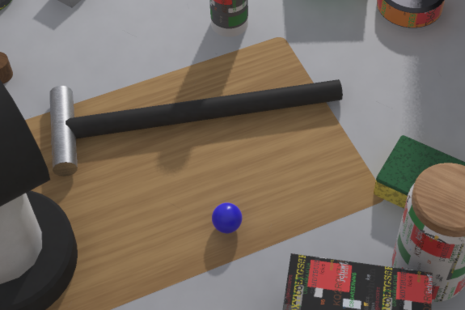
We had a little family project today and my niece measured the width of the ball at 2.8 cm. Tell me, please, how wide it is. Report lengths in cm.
2.8 cm

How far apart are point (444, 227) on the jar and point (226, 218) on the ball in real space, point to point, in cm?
around 21.9 cm

